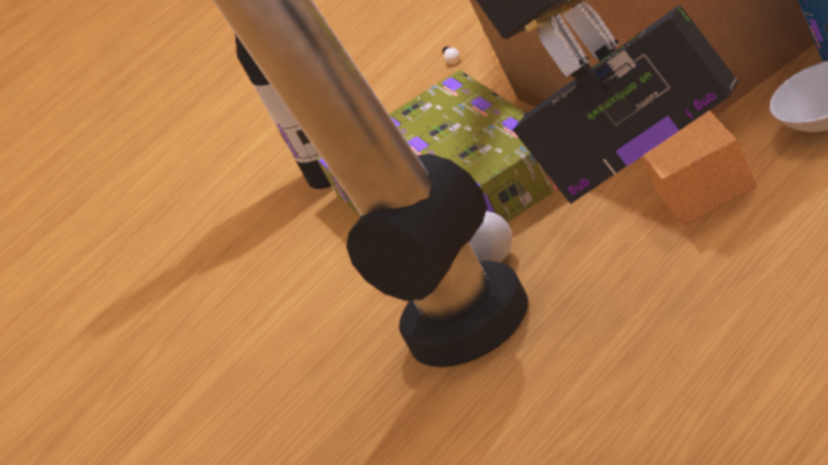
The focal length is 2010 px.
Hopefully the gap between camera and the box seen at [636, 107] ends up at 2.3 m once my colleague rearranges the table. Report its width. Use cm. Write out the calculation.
Distance: about 168.7 cm
Endpoints: (596, 65), (654, 146)
Size in the image = sqrt((654 - 596)^2 + (146 - 65)^2) = 100 px
Actual size = distance * size in the image / focal length = 168.7 * 100 / 2010 = 8.4 cm
